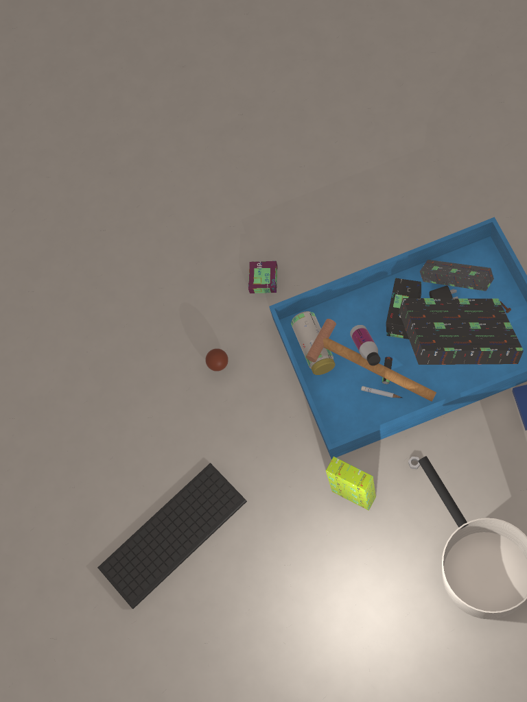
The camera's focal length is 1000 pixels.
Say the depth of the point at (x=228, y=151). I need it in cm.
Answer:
274
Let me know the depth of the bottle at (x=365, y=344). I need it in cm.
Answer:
236
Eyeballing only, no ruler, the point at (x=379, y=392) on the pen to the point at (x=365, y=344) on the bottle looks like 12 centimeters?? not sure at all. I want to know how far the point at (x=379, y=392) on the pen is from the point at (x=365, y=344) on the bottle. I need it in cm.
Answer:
13
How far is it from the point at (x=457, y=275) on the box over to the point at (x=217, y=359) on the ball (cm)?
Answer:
62
